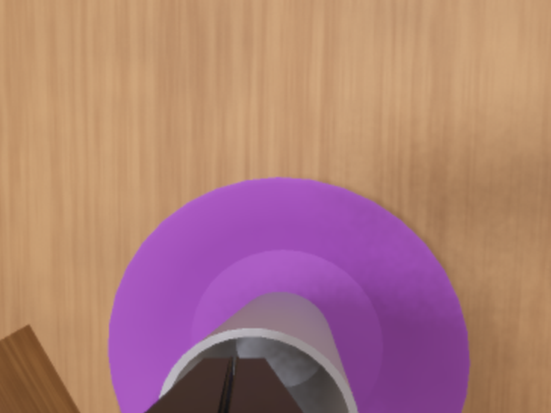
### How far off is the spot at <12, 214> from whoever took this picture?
31 centimeters

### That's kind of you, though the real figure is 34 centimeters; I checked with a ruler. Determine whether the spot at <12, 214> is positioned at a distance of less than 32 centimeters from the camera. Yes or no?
no

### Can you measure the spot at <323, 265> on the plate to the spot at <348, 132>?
7 centimeters

